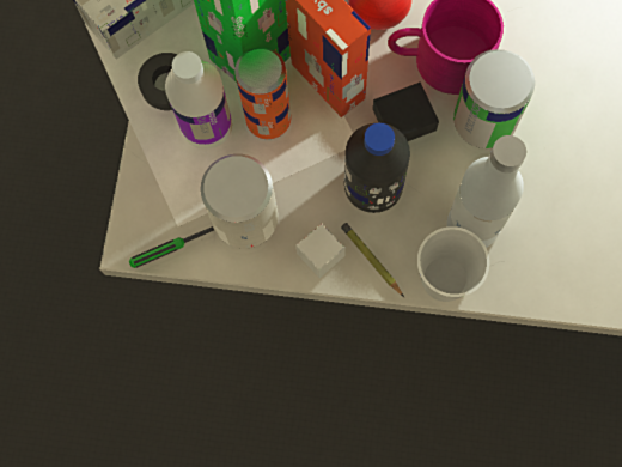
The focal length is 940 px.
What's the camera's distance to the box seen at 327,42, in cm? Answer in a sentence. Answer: The distance between the lens and the box seen at 327,42 is 96 cm.
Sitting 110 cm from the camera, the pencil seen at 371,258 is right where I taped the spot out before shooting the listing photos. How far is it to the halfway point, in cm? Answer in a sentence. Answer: Going by the figure you gave, it's 55 cm.
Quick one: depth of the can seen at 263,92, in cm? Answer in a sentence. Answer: The camera depth at the can seen at 263,92 is 102.1 cm.
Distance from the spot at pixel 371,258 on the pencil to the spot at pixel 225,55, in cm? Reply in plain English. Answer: Straight-line distance, the spot at pixel 371,258 on the pencil to the spot at pixel 225,55: 29.6 cm.
